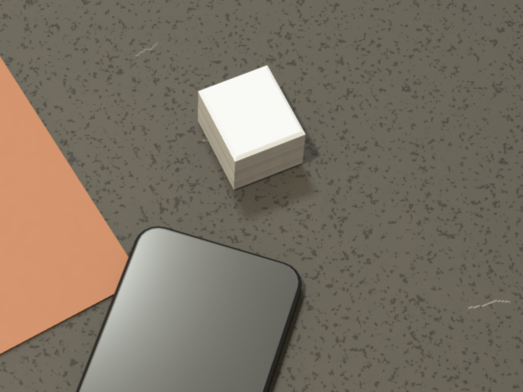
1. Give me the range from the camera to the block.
The depth is 74 centimetres.
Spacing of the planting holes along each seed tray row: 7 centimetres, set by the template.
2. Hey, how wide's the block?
Just about 4 centimetres.
